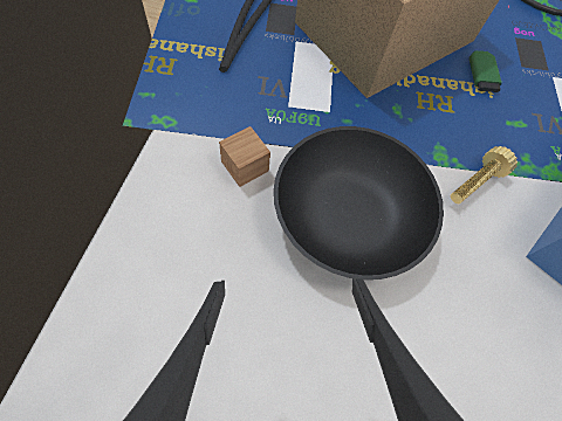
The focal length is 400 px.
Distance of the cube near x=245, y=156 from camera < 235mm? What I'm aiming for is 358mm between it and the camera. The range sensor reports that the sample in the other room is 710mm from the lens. No
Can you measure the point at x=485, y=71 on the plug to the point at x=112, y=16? About 742mm
